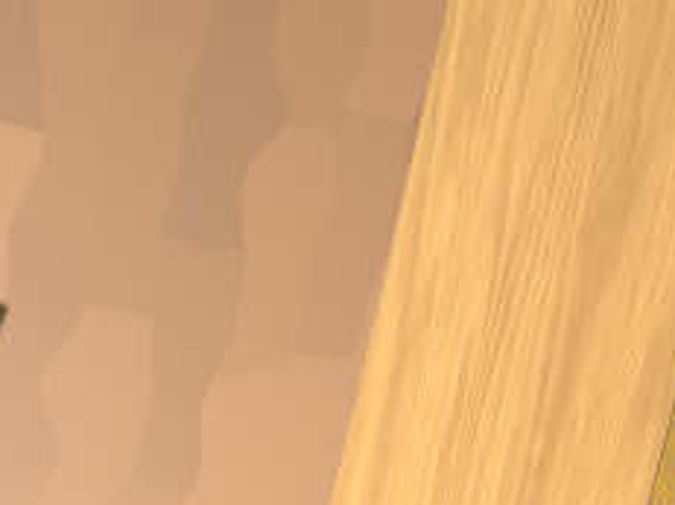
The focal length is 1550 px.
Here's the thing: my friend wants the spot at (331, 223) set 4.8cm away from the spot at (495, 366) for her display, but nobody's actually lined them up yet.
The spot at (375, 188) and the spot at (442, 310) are 4.1cm apart.
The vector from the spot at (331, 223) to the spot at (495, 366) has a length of 6.4cm.
